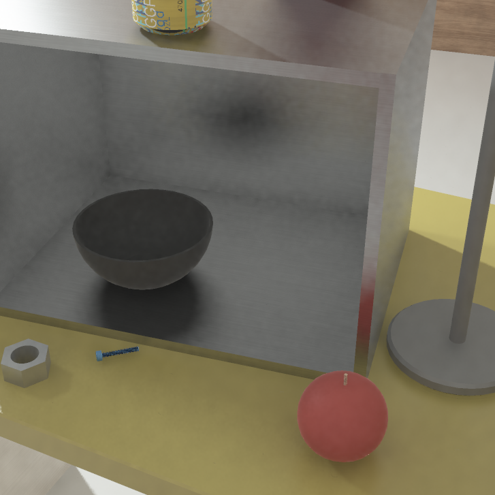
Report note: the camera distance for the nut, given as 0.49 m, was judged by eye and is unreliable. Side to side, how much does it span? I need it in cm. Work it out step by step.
Distance ~ 74.8 cm
Edge pixels: (1, 368), (49, 358)
Apparent size = sqrt((49 - 1)**2 + (368 - 358)**2) = 49 px
Focal length ~ 850 px
Physical size = distance * apparent size / focal length = 74.8 * 49 / 850 = 4.3 cm
